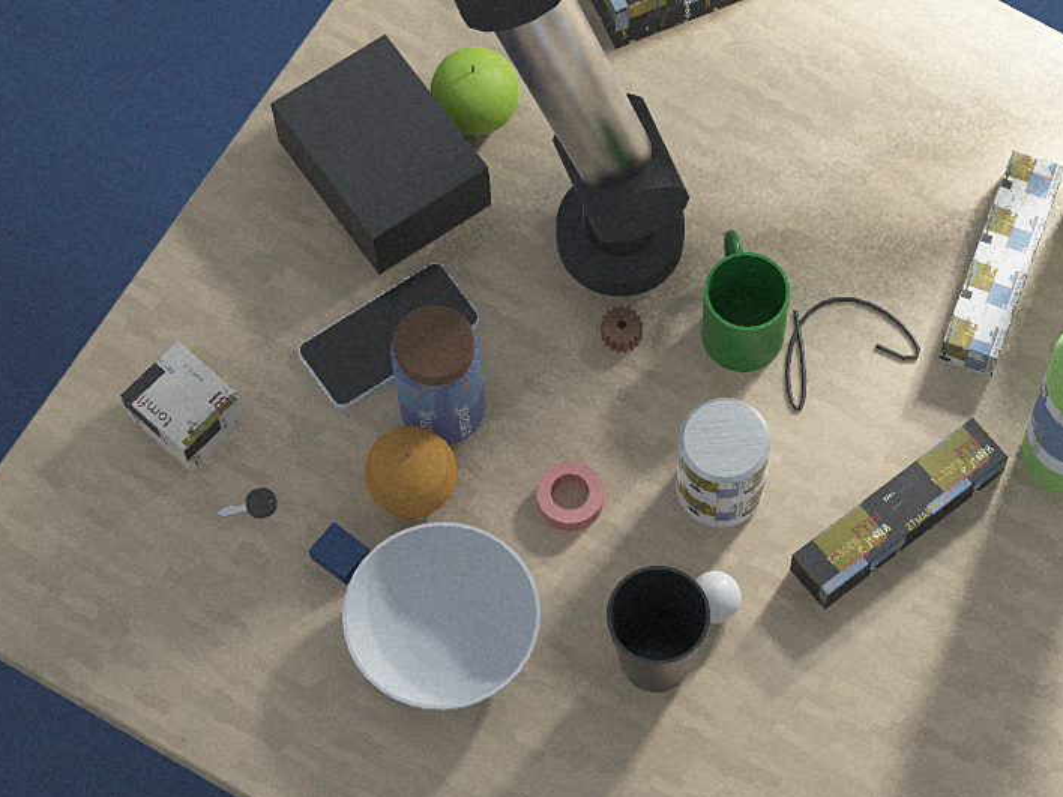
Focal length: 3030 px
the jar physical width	7cm
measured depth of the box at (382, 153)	253cm
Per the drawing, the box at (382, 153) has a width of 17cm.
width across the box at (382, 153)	17cm
